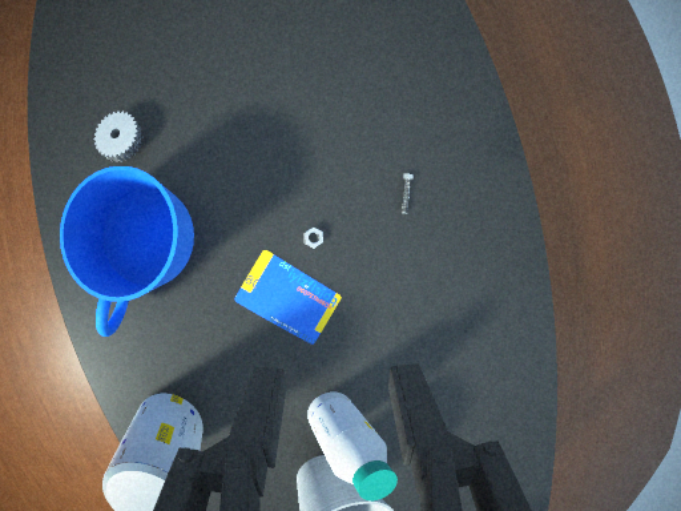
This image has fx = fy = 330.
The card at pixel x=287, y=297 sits 0.3 m from the camera.
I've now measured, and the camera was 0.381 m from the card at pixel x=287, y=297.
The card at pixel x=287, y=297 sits 0.381 m from the camera.
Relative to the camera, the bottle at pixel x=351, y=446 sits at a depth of 0.284 m.
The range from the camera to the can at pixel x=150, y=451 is 0.217 m.
